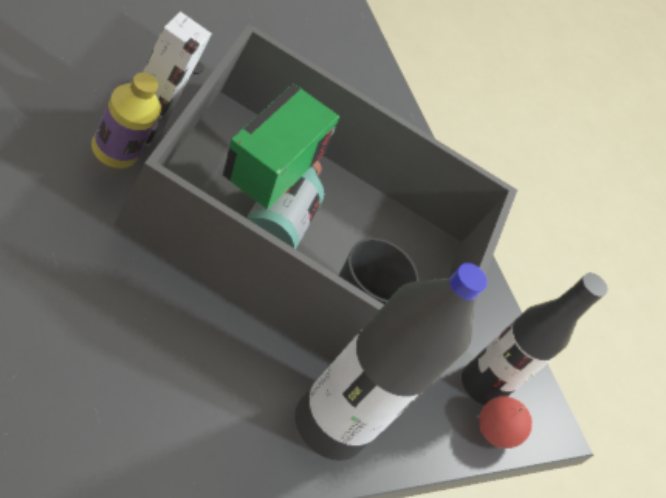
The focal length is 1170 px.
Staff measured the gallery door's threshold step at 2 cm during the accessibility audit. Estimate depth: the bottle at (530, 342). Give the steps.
Physical size ≈ 5.9 cm
Edge pixels: (517, 317), (554, 357)
Size in the image = √((554 − 517)² + (357 − 317)²) = 54 px
Distance from the camera = focal length × physical size / size in the image = 1170 × 5.9 / 54 = 127.8 cm
